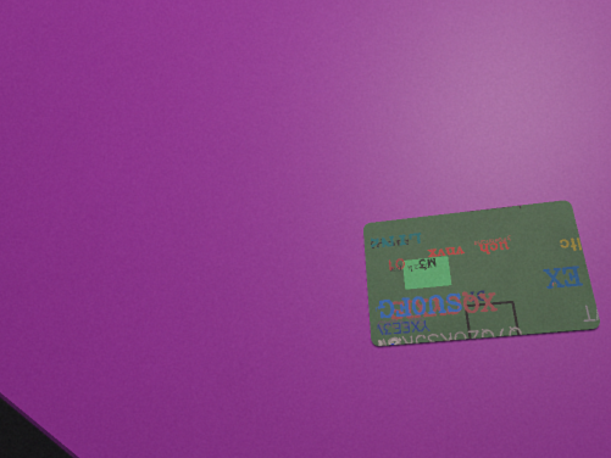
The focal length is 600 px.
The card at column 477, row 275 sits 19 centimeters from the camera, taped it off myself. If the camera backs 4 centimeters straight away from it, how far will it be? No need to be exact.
That would be 23 centimeters.
